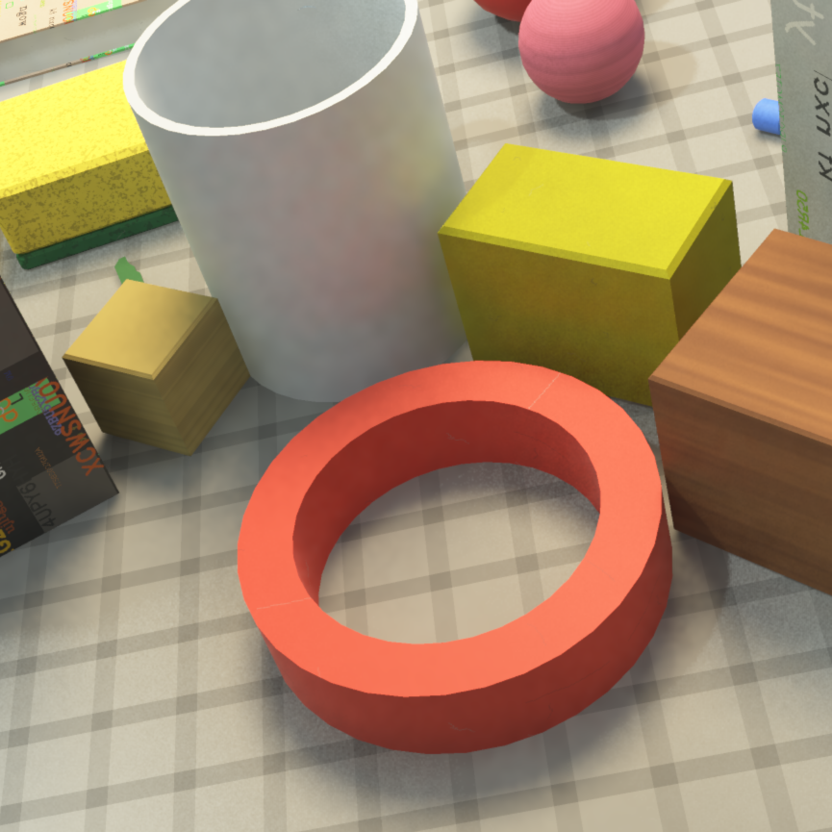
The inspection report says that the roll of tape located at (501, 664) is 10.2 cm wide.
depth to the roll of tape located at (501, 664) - 35.8 cm
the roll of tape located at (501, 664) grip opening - 10.2 cm
